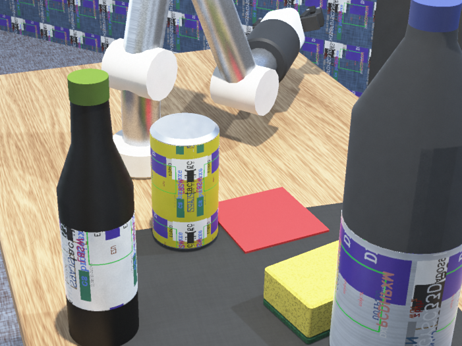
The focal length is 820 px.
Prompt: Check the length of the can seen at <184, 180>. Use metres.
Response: Approximately 0.133 m

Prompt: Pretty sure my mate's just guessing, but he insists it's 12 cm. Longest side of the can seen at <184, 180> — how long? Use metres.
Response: Approximately 0.133 m

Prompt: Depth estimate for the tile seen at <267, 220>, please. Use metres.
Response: Approximately 0.847 m

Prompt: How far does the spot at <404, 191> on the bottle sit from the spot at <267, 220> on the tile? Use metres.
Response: Approximately 0.347 m

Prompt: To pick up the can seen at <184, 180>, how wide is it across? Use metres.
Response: Approximately 0.064 m

